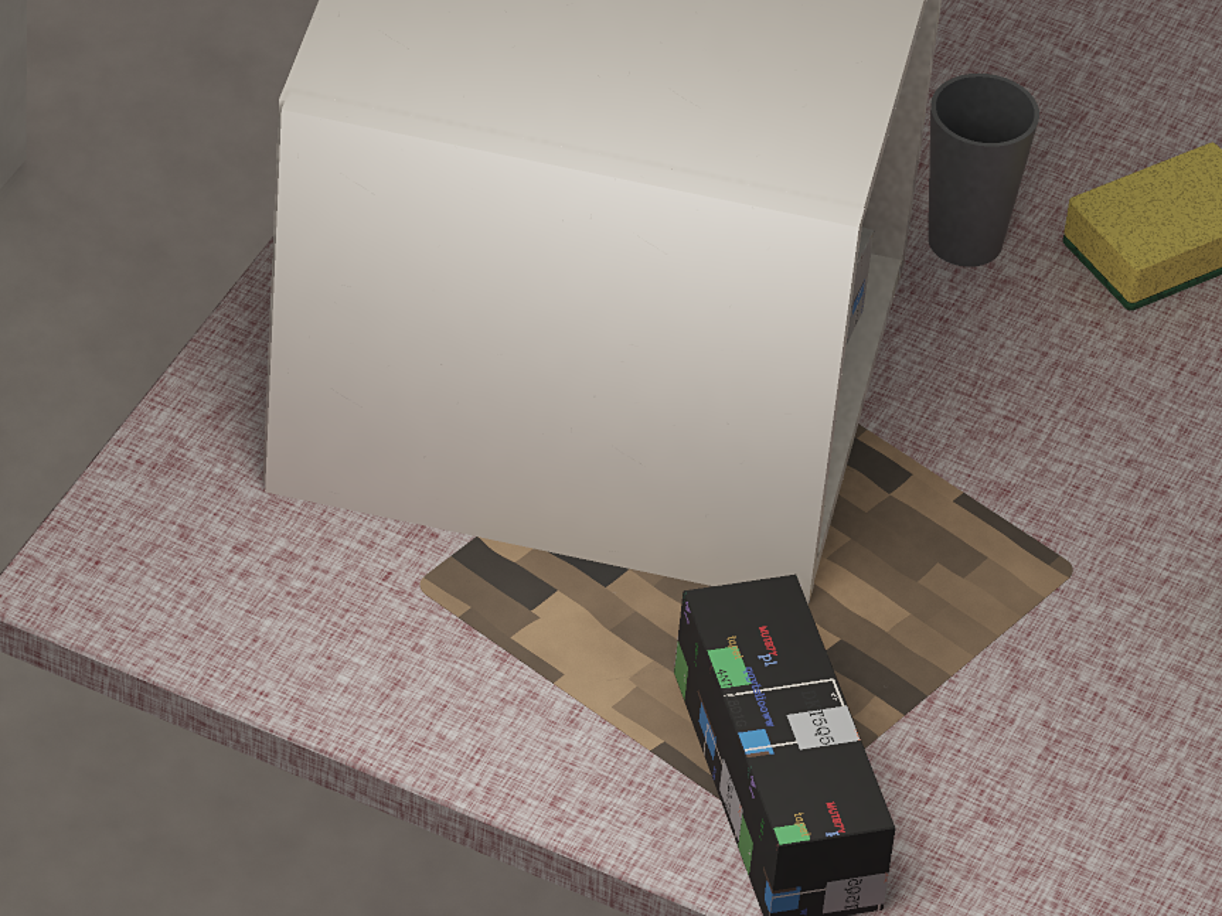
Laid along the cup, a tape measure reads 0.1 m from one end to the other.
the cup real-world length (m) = 0.1
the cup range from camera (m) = 3.08
